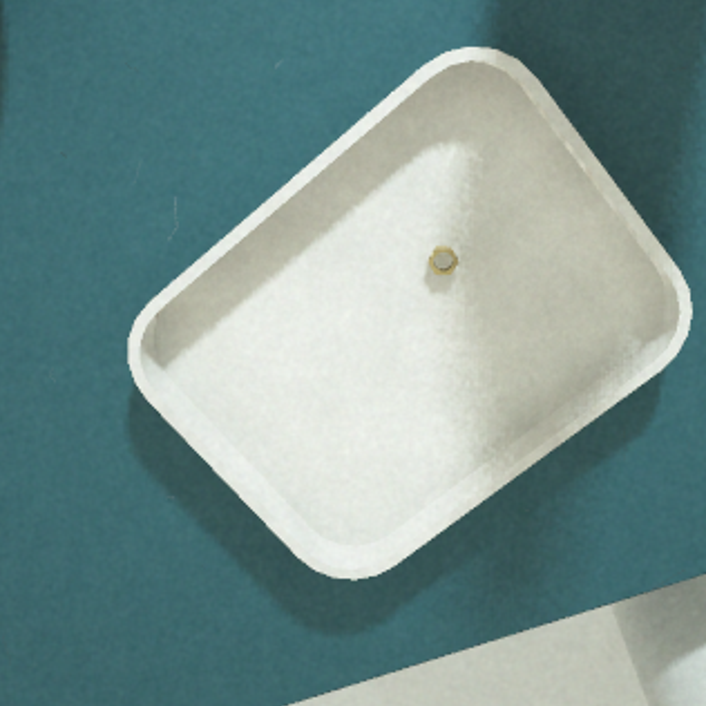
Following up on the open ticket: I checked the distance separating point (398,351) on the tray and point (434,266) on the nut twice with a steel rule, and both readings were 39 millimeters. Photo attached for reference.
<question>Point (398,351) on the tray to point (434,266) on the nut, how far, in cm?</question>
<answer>3.9 centimeters.</answer>
